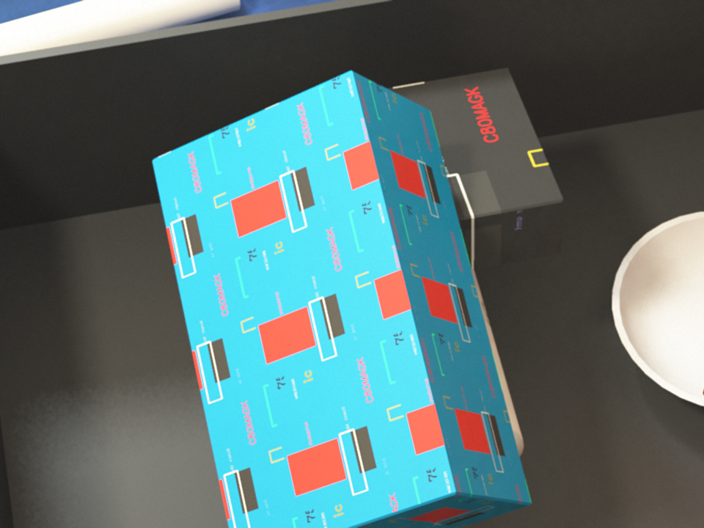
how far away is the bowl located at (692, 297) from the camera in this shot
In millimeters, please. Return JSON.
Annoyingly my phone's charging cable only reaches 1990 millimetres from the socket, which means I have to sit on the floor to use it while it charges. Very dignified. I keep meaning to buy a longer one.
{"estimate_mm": 888}
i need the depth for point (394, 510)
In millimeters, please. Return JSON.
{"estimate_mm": 698}
